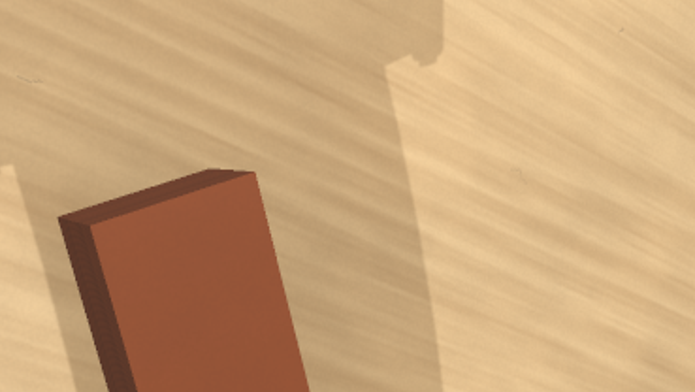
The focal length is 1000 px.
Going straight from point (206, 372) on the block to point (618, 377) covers 142 mm.
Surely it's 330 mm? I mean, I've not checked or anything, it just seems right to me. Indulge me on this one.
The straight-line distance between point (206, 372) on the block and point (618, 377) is 142 mm.
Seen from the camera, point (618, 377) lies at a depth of 292 mm.
